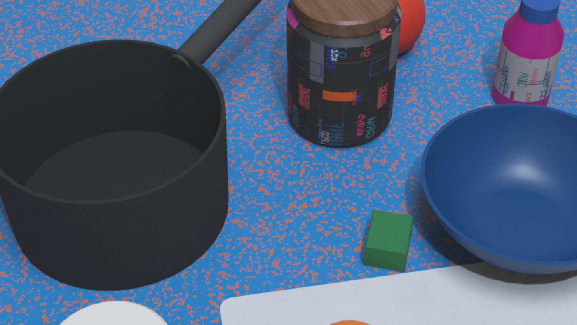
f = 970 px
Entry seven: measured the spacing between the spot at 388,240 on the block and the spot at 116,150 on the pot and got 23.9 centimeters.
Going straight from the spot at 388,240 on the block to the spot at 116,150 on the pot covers 23.9 centimeters.
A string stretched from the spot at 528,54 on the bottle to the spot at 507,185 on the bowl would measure 10.8 centimeters.
